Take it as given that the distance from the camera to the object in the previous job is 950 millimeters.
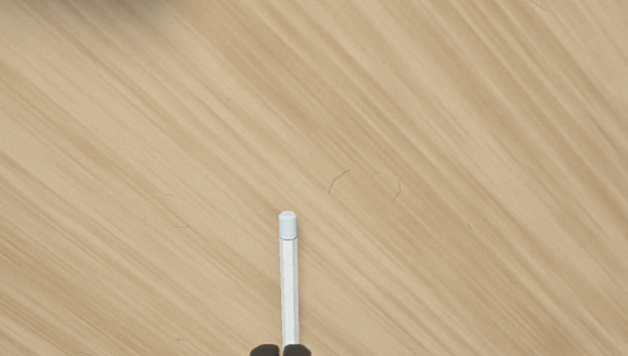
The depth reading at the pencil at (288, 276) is 183 millimeters.
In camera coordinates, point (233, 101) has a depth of 167 millimeters.
